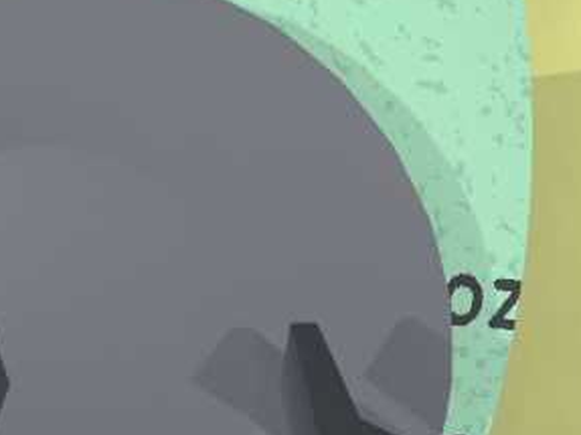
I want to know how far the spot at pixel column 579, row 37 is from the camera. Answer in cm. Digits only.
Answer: 29.3
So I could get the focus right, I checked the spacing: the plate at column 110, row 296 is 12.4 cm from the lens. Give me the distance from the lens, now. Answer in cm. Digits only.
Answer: 12.4
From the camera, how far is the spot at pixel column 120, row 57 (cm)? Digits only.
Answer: 11.7
